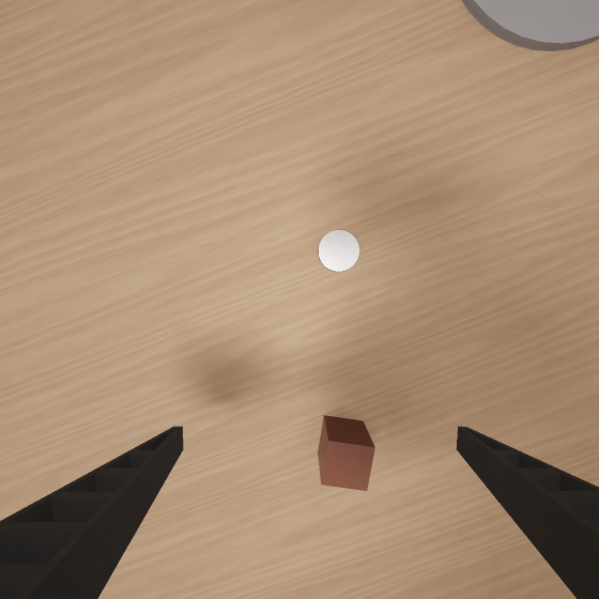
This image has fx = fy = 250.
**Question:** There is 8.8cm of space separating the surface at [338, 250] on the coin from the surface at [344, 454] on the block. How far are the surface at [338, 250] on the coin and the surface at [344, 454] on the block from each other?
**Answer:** 8.8cm.

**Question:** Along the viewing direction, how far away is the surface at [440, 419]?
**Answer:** 12.6cm.

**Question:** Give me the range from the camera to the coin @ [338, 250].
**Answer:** 11.7cm.

